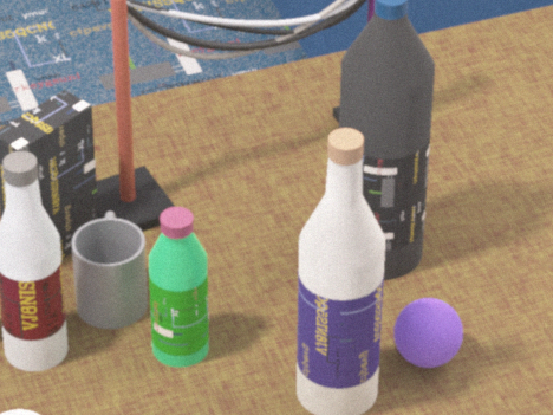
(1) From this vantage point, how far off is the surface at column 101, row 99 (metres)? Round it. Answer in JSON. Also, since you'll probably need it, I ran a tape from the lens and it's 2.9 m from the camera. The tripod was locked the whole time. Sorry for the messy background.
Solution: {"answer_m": 2.9}
